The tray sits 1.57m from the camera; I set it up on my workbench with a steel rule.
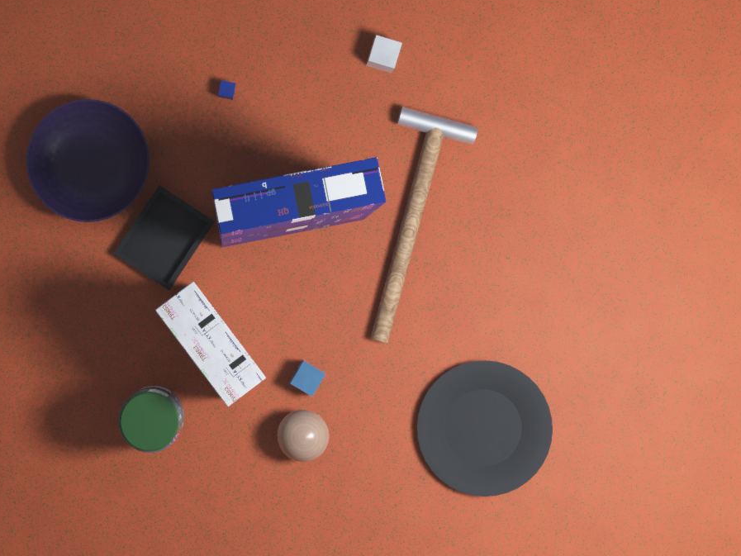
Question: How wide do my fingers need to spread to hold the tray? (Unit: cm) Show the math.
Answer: Depth ≈ 157.0 cm (given)
Endpoints: (136, 219), (191, 255)
Apparent span = √((191 − 136)² + (255 − 219)²) = 66 px
Focal length ≈ 1450 px
Actual span = depth × apparent span / focal length = 157.0 × 66 / 1450 = 7.1 cm
